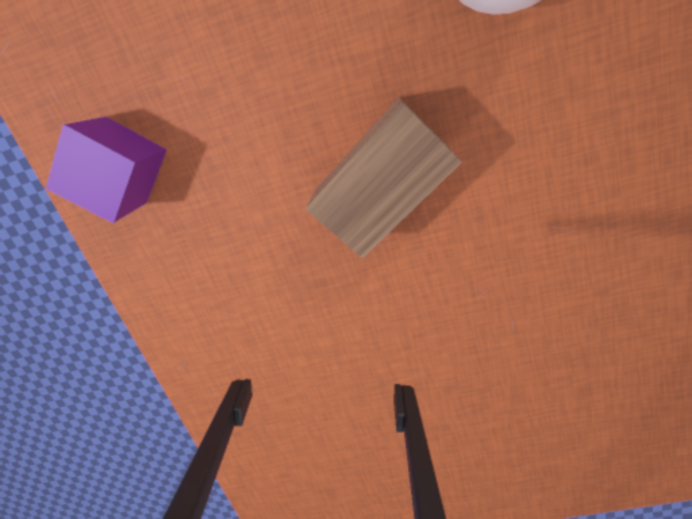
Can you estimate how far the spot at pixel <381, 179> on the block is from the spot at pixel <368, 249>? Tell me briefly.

Approximately 41 mm.

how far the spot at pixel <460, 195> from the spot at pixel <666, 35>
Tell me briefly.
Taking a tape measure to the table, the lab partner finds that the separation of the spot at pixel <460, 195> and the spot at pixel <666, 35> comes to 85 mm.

85 mm

